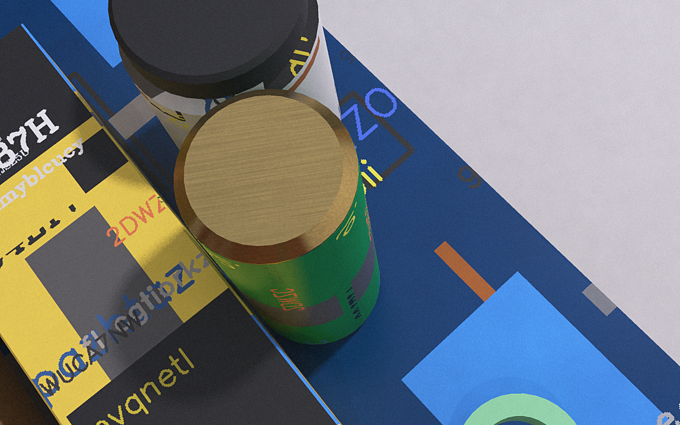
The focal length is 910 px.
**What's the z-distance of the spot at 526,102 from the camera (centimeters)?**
129 cm.

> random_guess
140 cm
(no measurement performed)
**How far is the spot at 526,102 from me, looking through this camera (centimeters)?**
129 cm.

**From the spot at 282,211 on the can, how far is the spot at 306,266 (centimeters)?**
2 cm.

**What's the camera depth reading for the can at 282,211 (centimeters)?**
24.8 cm.

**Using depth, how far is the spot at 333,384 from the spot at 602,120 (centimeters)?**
99.8 cm.

